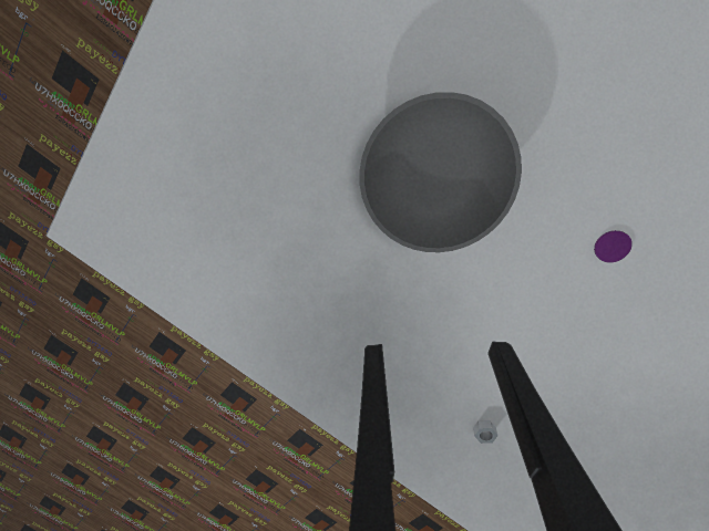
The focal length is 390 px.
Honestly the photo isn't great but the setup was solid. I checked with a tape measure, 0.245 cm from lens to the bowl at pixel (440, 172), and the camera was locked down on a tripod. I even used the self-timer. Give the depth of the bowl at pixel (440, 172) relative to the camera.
I think there's been a mix-up: it looks like 0.245 meters, not 0.245 cm.
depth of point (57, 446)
Approximately 1.51 meters.
